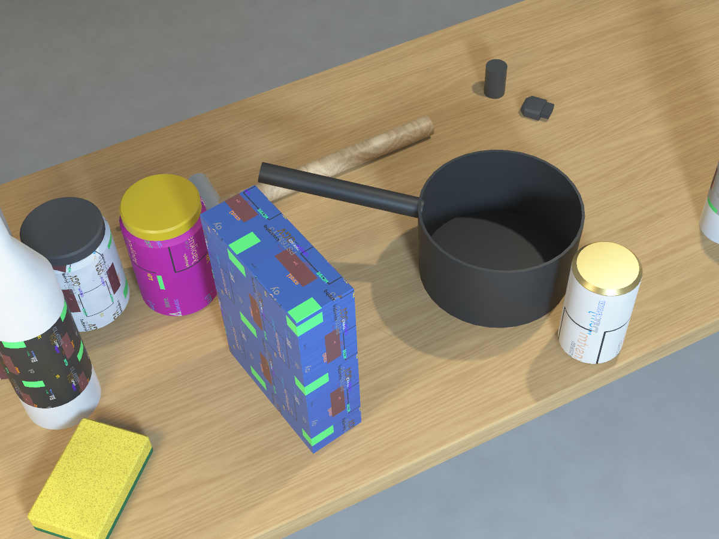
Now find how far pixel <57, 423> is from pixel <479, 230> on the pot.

~49.4 cm

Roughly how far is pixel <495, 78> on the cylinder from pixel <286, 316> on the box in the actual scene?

~56.2 cm

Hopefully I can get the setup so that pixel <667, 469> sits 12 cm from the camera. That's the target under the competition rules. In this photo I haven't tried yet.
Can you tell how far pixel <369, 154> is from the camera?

~123.9 cm

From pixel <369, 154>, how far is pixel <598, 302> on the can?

~37.1 cm

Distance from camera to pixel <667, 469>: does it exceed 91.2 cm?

Yes

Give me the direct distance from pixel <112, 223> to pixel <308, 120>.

~27.4 cm

